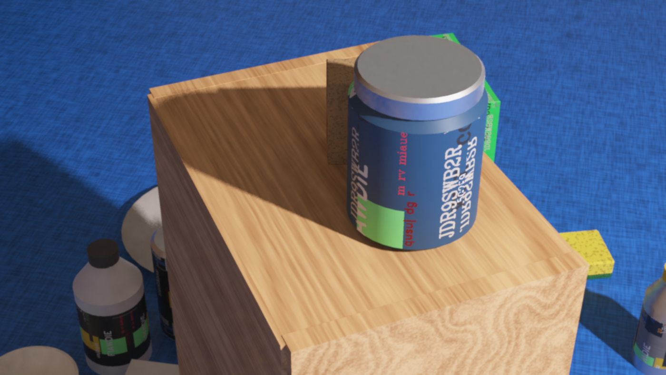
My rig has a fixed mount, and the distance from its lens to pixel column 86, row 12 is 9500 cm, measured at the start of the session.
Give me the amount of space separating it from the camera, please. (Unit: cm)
9500 cm can't be right. It looks like about 176.7 cm.
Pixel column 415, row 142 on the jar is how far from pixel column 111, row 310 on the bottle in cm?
54.9 cm
